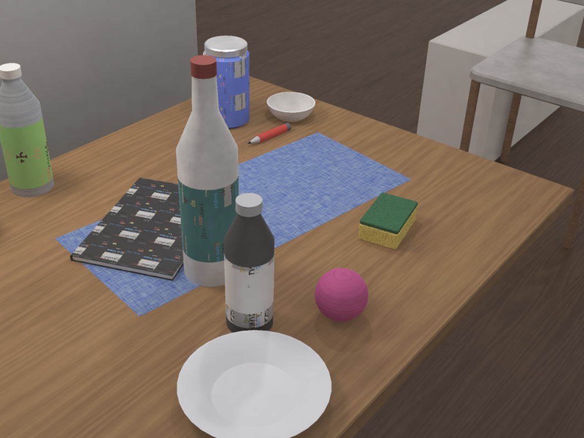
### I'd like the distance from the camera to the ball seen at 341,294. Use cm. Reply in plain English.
Seen from the camera, the ball seen at 341,294 lies at a depth of 88.7 cm.

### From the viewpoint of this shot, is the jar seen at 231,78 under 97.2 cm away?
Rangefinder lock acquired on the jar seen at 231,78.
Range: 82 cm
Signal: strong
yes

